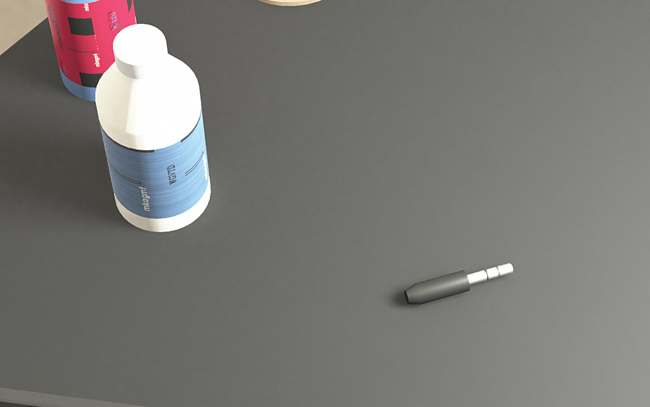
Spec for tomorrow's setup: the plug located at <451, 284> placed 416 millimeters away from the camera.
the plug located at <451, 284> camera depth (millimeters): 1004
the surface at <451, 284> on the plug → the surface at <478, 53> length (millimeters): 193
